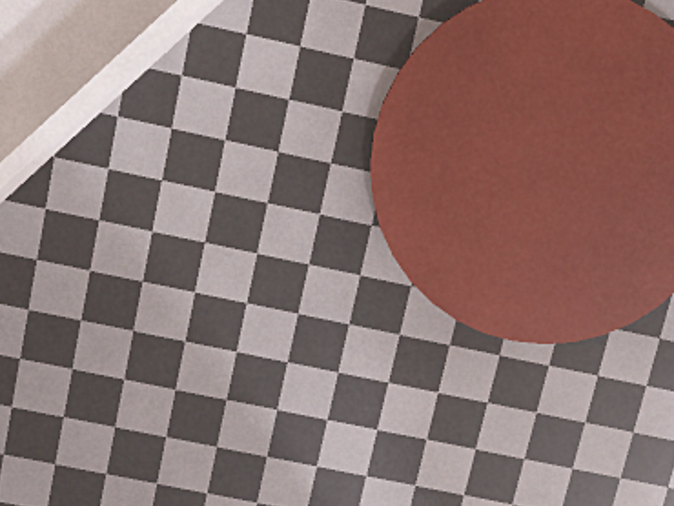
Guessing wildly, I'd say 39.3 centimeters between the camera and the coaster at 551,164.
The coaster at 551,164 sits 26.4 centimeters from the camera.
